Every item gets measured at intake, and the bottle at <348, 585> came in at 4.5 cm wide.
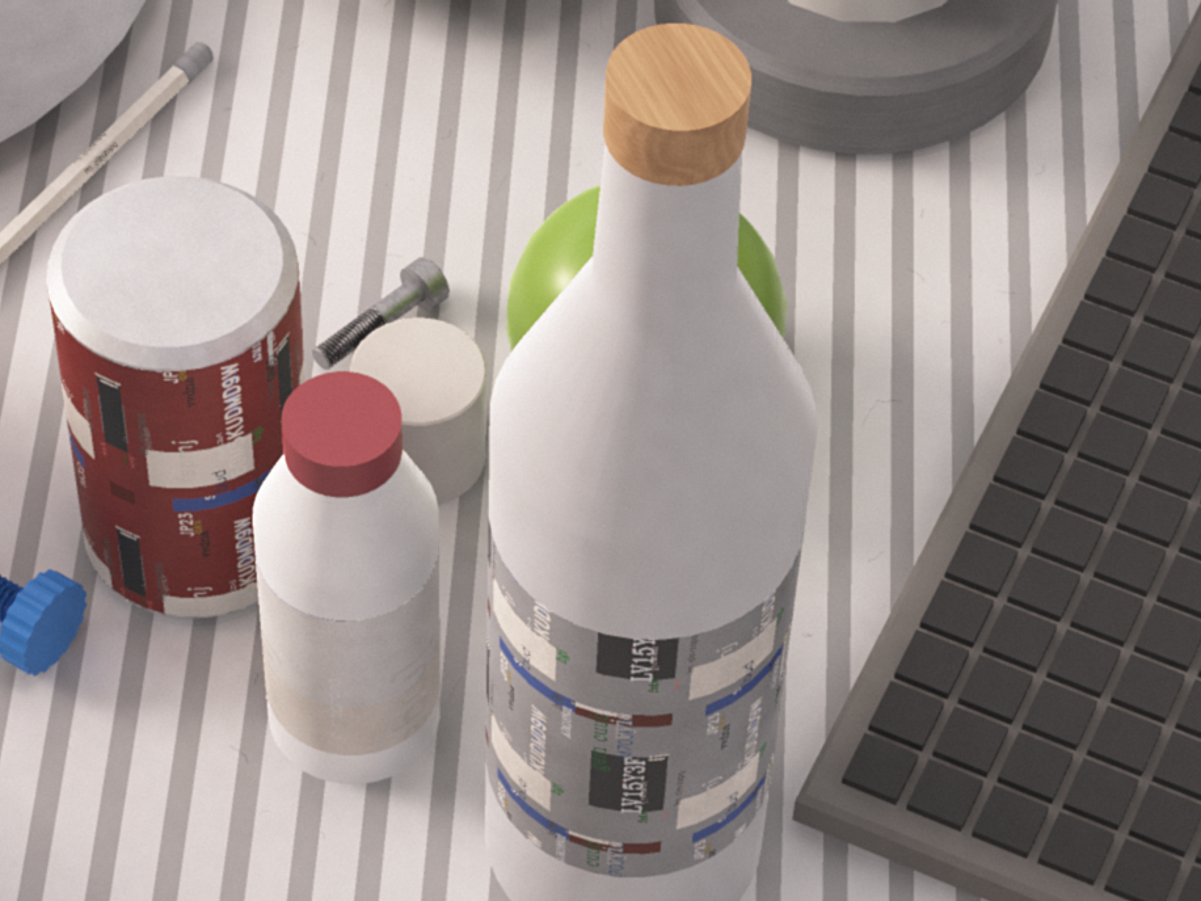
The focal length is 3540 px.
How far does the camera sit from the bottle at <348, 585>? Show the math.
Physical size = 4.5 cm, as given
Endpoints: (257, 581), (439, 574)
Apparent size = sqrt((439 - 257)^2 + (581 - 574)^2) = 182 px
Depth = focal length * physical size / apparent size = 3540 * 4.5 / 182 = 87.5 cm
